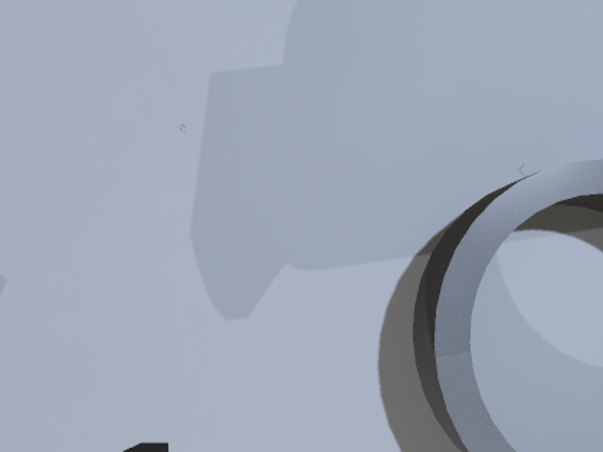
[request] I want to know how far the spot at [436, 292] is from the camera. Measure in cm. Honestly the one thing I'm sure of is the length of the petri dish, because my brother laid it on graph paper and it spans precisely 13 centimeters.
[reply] 15 centimeters
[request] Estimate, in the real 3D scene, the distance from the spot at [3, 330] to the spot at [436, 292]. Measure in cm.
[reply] 11 centimeters
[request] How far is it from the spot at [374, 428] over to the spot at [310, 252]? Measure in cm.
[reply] 5 centimeters
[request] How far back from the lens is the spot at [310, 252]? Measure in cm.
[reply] 17 centimeters
